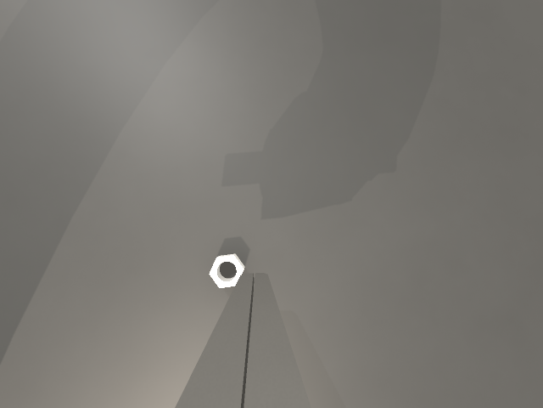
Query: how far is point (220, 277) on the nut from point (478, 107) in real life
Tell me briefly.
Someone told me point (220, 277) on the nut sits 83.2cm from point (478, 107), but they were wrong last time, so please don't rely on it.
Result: 24.1cm
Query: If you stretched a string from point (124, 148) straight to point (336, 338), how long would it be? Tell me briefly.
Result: About 20cm, straight-line.
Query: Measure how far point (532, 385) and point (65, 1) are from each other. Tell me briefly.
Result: Around 44.4cm, point to point.
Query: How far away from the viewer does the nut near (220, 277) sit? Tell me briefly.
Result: 14.2cm or so.
